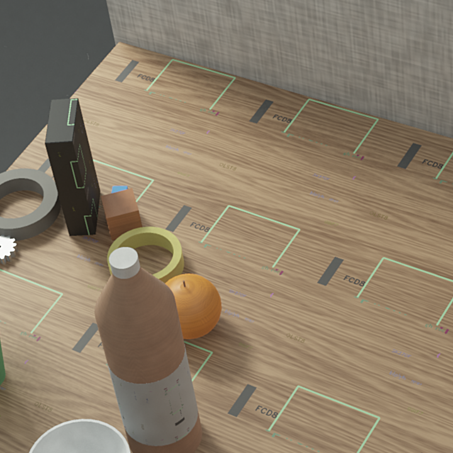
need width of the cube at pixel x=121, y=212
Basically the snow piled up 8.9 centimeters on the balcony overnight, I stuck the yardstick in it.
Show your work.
Distance from the camera ≈ 209.4 cm
Edge pixels: (105, 218), (138, 210)
Apparent span = √((138 − 105)² + (218 − 210)²) = 34 px
Focal length ≈ 1610 px
True span = distance from the camera × apparent span / focal length = 209.4 × 34 / 1610 = 4.4 cm
